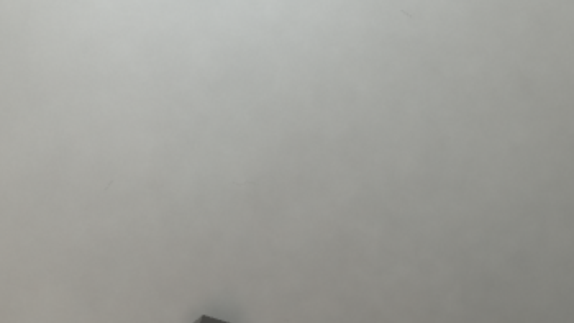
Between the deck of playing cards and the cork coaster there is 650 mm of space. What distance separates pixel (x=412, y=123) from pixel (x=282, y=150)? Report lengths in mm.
39
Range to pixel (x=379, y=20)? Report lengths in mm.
204
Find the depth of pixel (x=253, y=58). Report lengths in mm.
207
